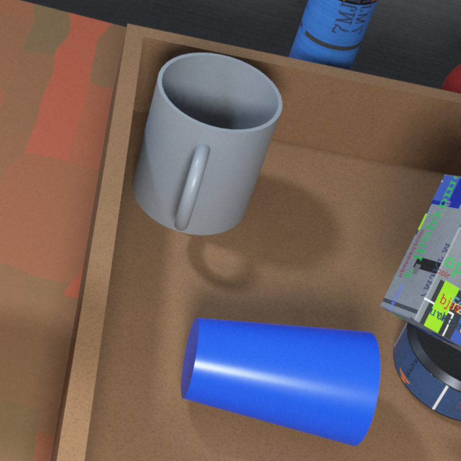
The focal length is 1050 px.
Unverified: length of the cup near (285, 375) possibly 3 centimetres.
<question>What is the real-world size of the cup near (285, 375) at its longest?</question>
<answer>11.7 centimetres</answer>
